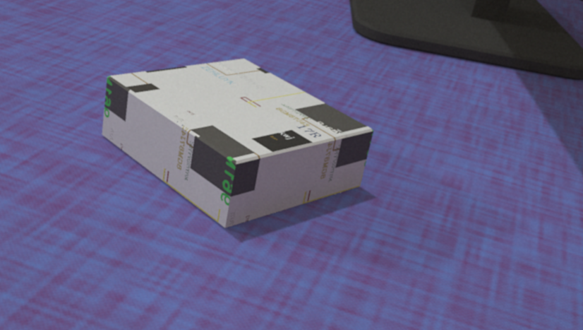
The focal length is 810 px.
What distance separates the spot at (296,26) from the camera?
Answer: Approximately 53.6cm.
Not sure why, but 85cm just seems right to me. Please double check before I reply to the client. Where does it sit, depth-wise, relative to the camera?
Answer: Approximately 53.6cm.
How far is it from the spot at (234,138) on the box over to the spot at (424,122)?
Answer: Approximately 15.5cm.
